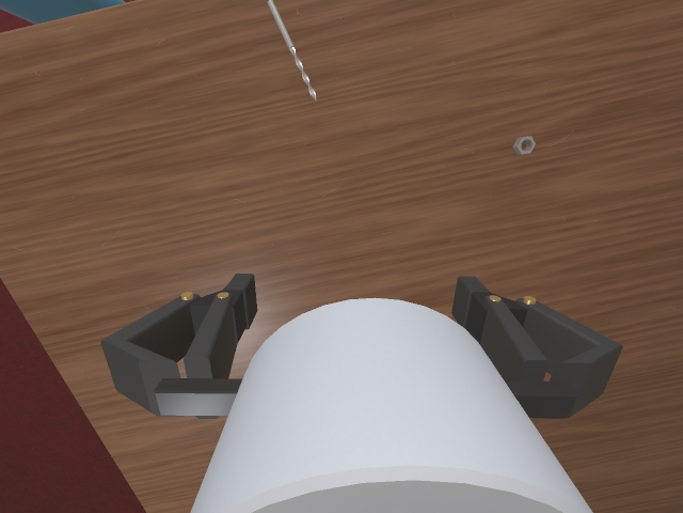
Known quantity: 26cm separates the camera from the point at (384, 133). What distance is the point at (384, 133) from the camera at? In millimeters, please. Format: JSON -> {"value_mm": 260}
